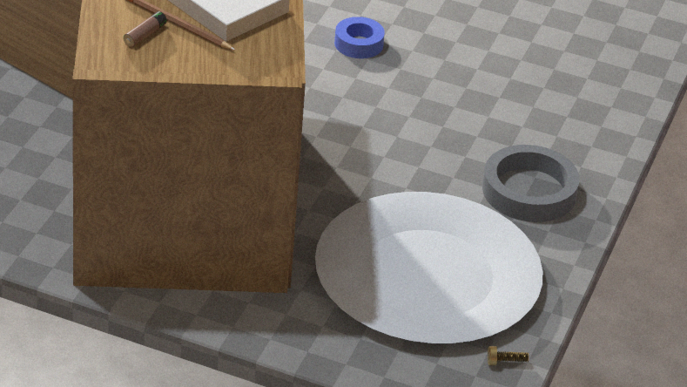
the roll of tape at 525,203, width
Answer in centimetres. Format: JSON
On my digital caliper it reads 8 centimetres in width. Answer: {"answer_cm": 8}
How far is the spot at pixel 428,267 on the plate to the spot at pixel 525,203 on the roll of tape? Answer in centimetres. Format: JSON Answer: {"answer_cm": 11}
